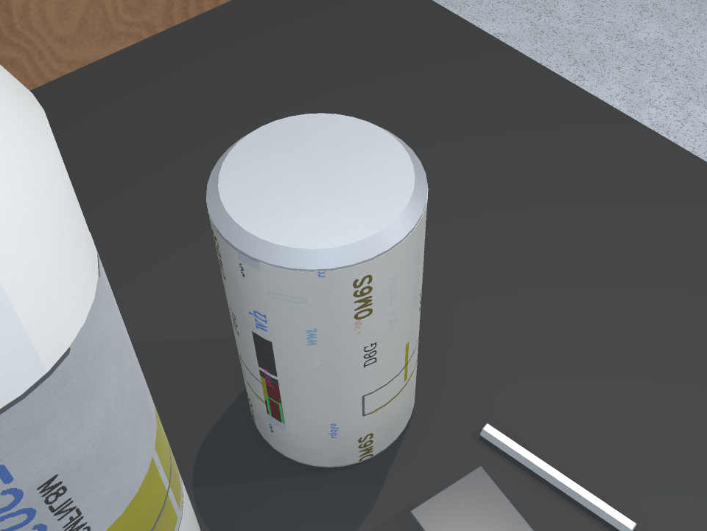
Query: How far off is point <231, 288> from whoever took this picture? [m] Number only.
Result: 0.262
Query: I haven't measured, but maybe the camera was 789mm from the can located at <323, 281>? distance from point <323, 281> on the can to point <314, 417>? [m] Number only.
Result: 0.073
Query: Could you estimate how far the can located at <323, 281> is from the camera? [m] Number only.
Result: 0.237
